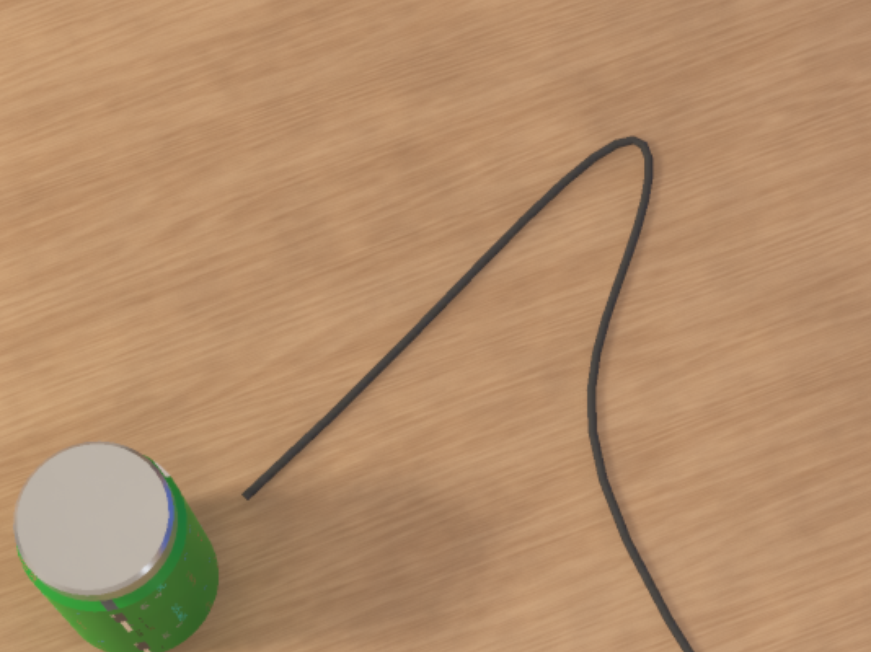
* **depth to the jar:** 1.168 meters
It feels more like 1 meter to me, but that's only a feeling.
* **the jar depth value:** 1.168 meters
